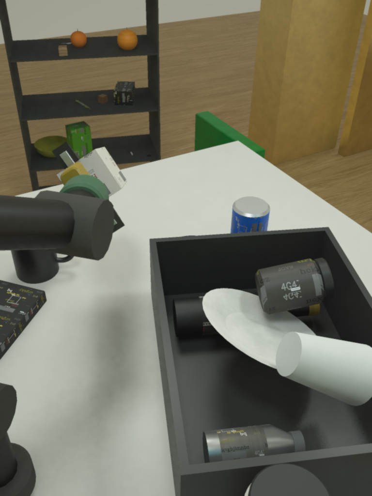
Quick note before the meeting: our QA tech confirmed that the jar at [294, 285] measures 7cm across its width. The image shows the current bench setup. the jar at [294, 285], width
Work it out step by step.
Physical size = 7.0 cm (as stated)
There's nothing to calculate: the width is 7.0 cm.
